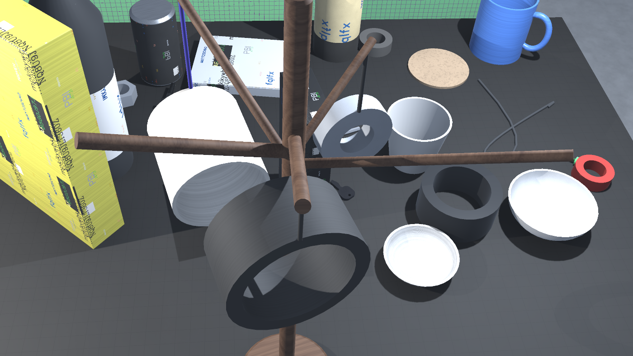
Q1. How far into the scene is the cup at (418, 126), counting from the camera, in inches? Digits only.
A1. 37.9

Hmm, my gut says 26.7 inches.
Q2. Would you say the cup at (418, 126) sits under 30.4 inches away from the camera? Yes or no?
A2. No.

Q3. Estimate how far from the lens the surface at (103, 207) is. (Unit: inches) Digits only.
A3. 31.8

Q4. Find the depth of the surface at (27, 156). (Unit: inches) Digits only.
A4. 30.5

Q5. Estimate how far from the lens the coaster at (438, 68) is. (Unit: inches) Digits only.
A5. 43.3

